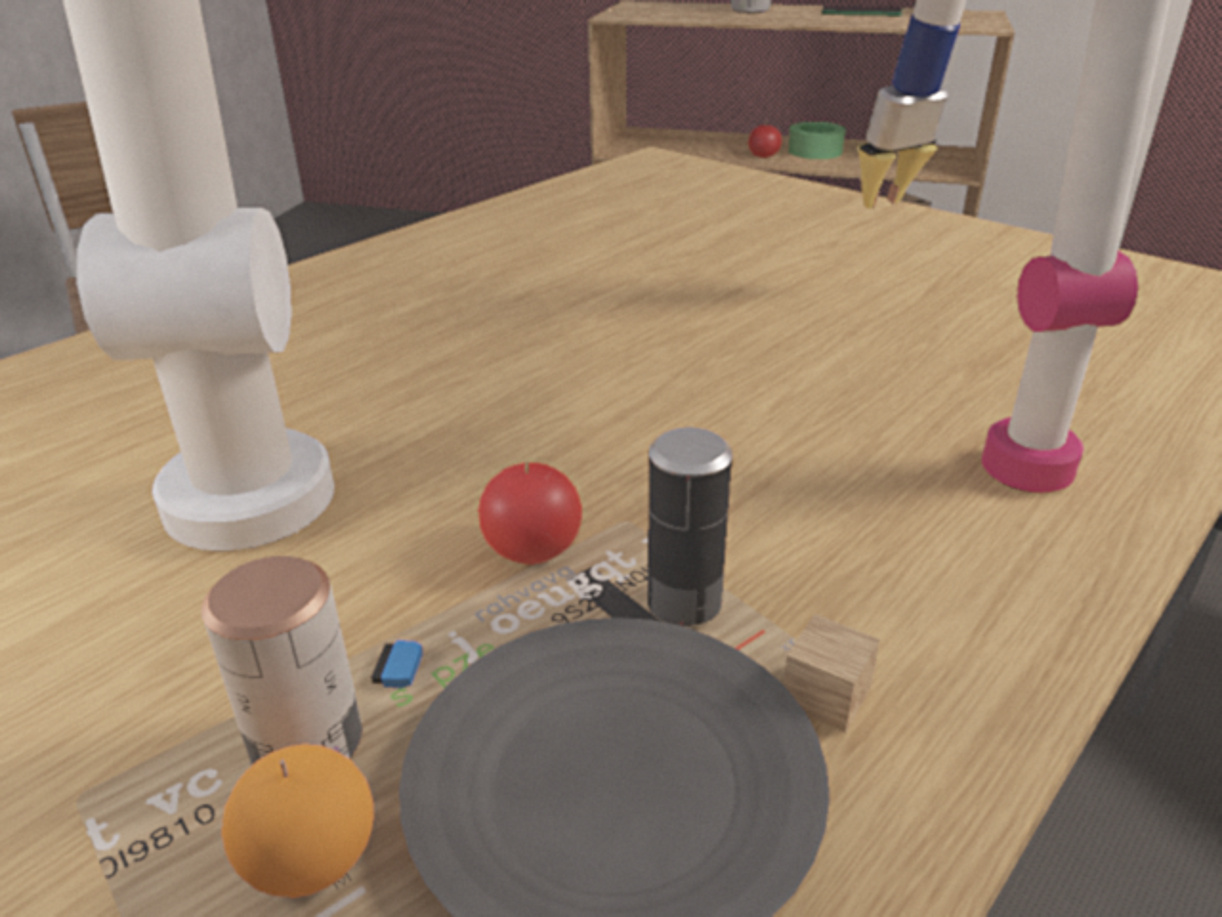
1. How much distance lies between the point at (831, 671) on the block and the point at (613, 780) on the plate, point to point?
14.2 centimetres
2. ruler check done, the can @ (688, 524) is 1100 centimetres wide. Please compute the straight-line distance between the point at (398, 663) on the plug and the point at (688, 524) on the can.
20.8 centimetres
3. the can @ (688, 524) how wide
I think there's been a mix-up: it looks like 5 centimetres, not 1100 centimetres.
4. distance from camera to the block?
55.8 centimetres
